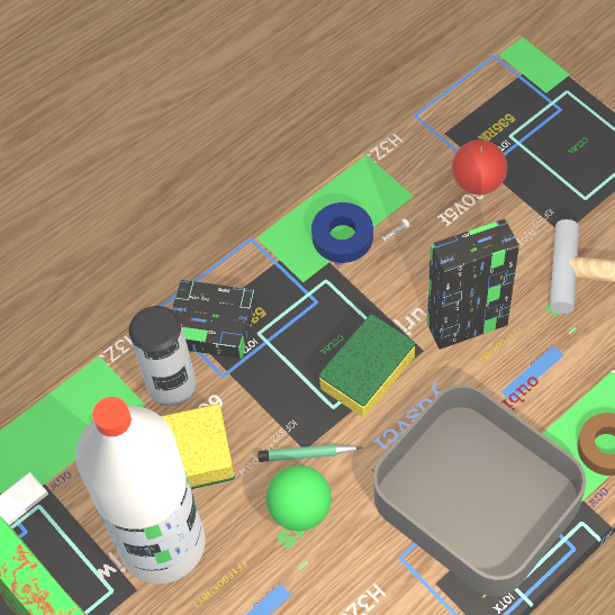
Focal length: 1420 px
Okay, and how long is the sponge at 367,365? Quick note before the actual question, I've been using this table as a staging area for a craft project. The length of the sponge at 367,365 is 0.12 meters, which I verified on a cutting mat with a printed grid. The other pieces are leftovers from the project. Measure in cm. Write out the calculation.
Physical size ≈ 12.0 cm (from the question)
There's nothing to calculate: the length is 12.0 cm.
